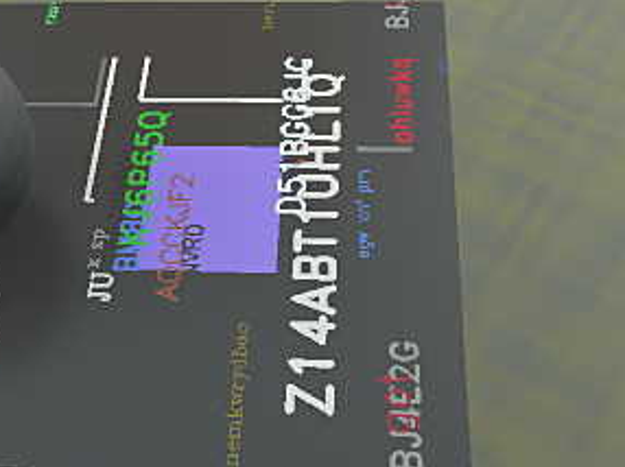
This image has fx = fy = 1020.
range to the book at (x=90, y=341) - 0.183 m.
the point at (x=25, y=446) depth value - 0.17 m.
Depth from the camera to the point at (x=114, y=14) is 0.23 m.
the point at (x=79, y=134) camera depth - 0.208 m.
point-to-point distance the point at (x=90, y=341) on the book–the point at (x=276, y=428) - 0.037 m.
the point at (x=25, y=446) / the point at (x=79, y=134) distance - 0.07 m.
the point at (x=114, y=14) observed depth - 0.23 m.
